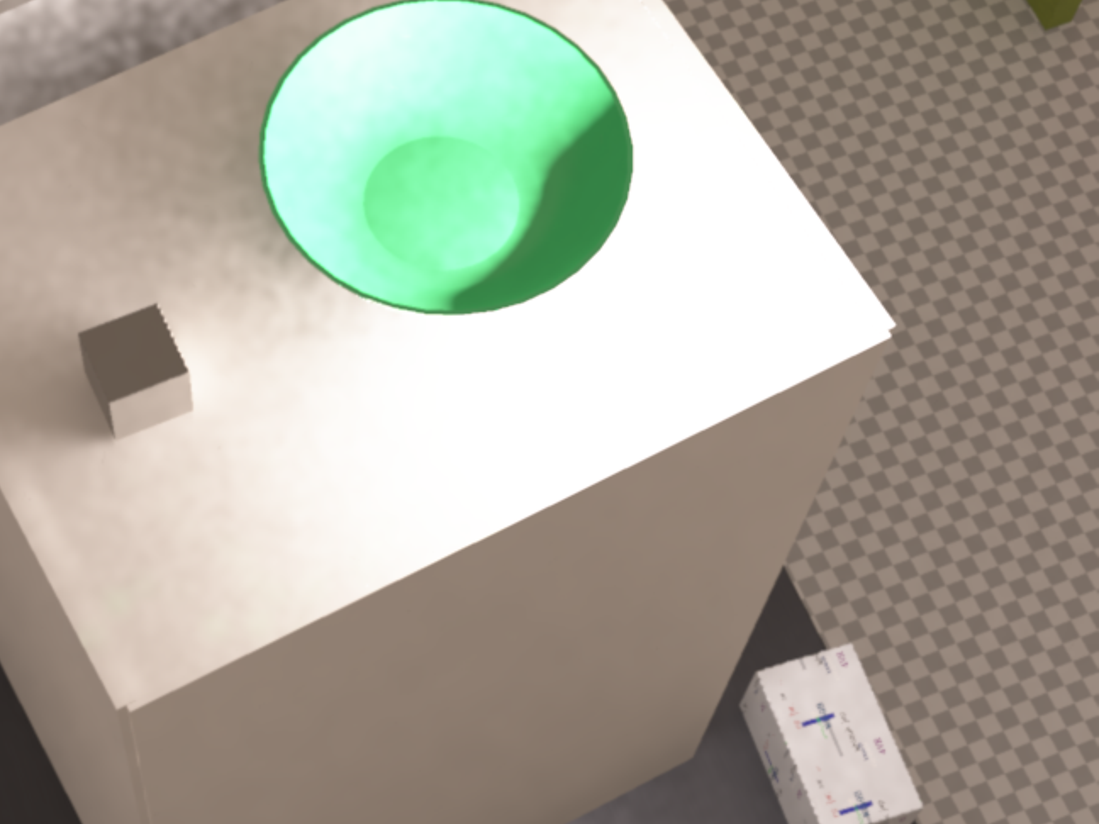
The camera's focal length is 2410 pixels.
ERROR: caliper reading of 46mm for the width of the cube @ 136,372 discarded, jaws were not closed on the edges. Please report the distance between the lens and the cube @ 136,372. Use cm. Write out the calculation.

Physical size ≈ 4.1 cm
Edge pixels: (93, 388), (180, 354)
Apparent size = √((180 − 93)² + (388 − 354)²) = 93 px
Distance = focal length × physical size ÷ apparent size = 2410 × 4.1 ÷ 93 = 106.2 cm
